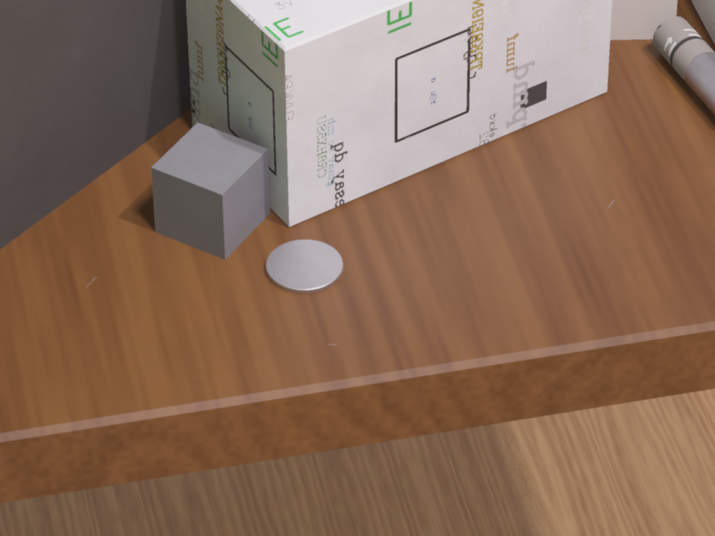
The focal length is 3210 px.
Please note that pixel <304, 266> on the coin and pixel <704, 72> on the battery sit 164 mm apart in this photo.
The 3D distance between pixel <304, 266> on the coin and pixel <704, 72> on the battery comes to 164 mm.
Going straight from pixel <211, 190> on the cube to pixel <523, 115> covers 125 mm.
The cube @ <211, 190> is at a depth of 1038 mm.
